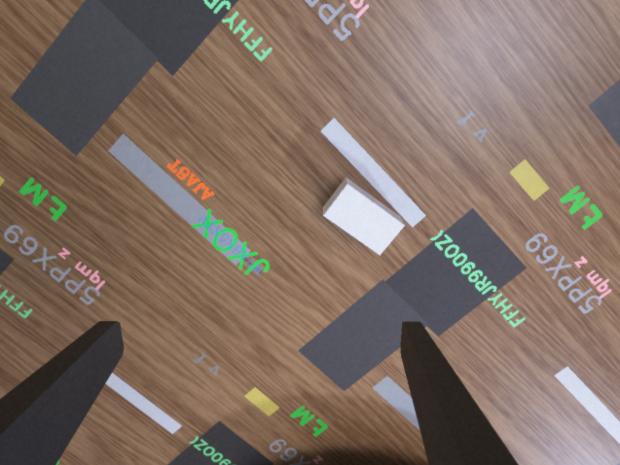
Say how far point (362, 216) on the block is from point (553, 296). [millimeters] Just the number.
126
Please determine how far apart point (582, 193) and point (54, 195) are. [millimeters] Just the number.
284
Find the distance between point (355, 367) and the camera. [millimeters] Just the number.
272
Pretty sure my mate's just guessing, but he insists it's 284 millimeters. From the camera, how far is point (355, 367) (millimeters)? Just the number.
272
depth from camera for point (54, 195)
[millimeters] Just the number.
242
